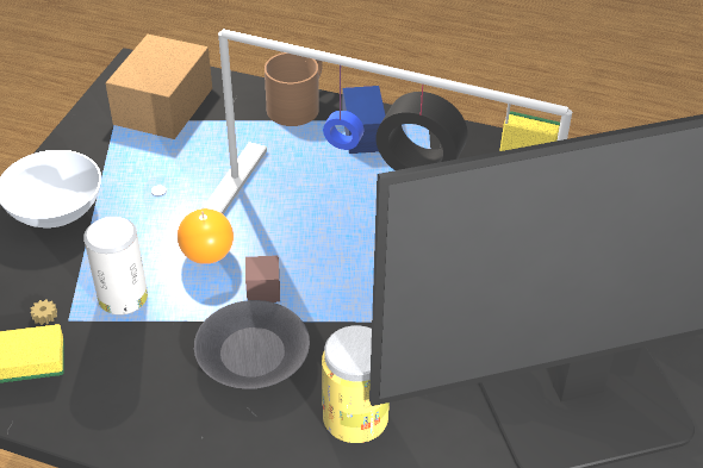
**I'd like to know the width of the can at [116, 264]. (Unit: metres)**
0.06

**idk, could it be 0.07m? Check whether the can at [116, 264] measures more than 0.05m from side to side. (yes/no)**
Yes.

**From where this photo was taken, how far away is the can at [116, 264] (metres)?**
1.36

